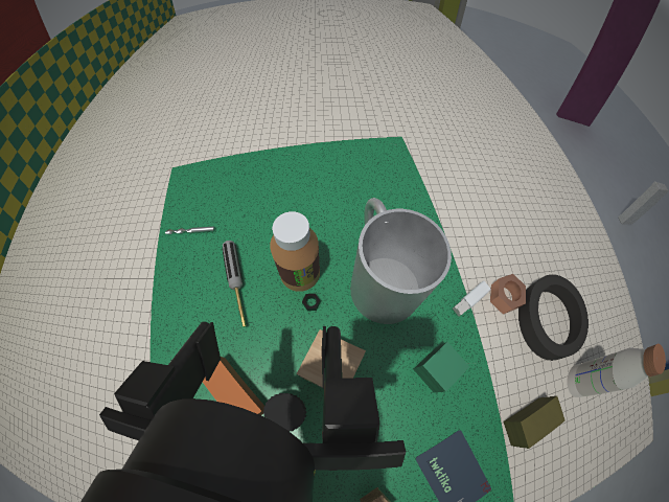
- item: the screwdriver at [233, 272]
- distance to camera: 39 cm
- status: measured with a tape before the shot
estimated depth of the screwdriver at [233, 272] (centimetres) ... 39
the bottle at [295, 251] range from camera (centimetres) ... 31.7
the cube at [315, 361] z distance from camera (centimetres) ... 30.3
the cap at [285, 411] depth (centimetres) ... 29.7
